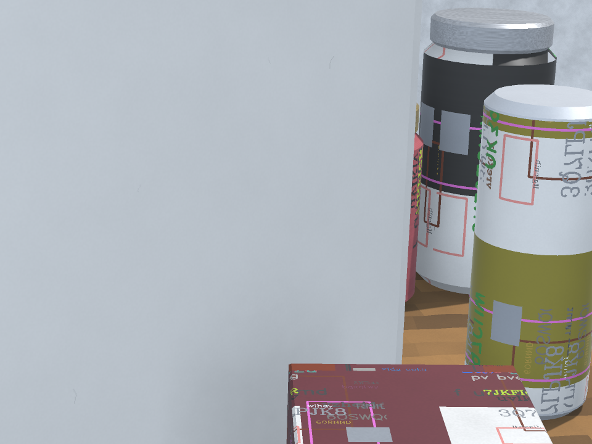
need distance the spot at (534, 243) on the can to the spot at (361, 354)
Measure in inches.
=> about 3.8 inches
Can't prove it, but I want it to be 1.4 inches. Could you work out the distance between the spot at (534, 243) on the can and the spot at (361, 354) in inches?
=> about 3.8 inches
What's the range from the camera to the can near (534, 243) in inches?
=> about 19.3 inches
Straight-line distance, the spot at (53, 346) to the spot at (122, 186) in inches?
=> about 2 inches
